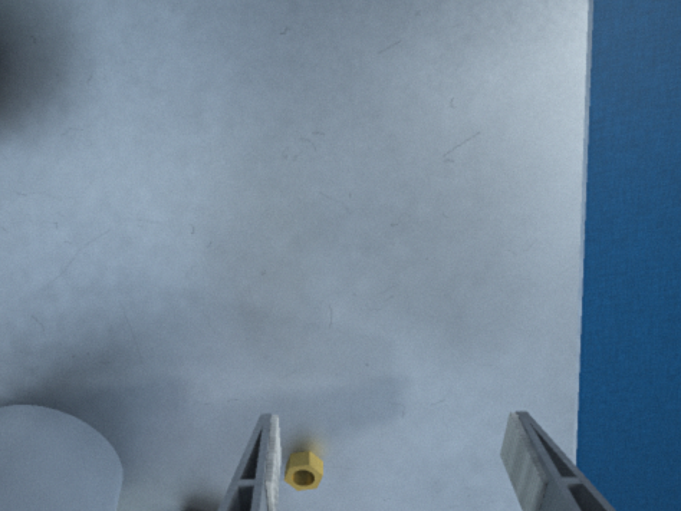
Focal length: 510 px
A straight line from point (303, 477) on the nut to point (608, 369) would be 132.7 cm long.
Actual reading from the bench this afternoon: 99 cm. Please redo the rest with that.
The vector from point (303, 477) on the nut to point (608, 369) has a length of 99 cm.
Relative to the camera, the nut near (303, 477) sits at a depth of 14.2 cm.
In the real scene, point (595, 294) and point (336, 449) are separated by 88.3 cm, point to point.
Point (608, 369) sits 98 cm from the camera.
